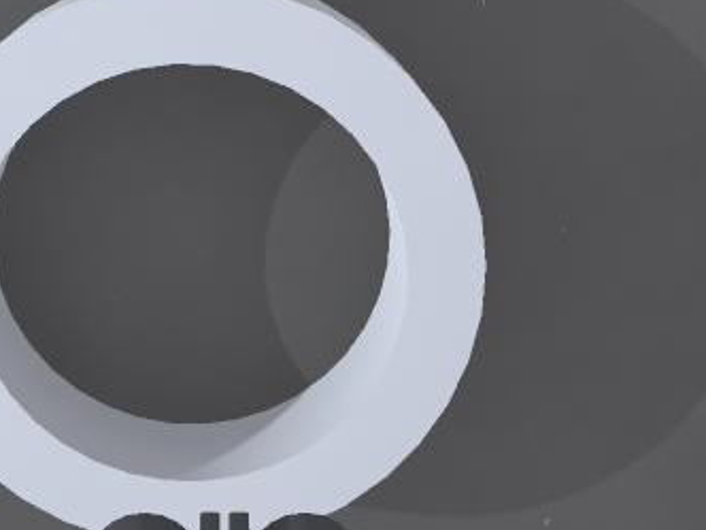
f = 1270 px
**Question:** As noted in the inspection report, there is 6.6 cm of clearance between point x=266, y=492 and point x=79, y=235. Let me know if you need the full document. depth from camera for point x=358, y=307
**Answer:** 27.4 cm

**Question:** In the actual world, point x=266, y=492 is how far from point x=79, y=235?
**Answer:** 6.6 cm

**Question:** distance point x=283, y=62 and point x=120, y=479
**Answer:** 9 cm

